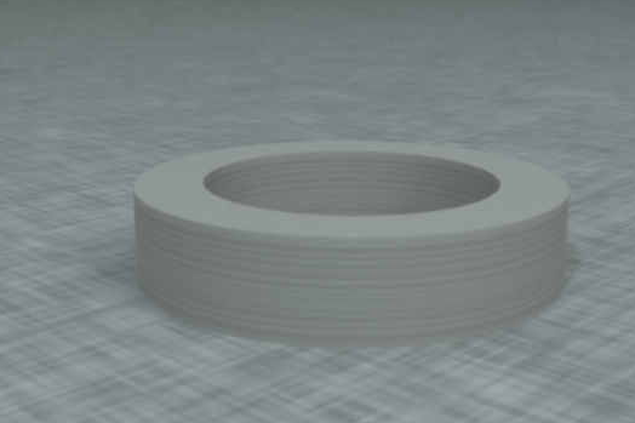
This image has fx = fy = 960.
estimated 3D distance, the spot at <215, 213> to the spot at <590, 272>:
10 centimetres
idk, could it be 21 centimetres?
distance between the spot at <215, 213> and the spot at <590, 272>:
10 centimetres
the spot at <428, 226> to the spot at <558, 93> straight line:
42 centimetres
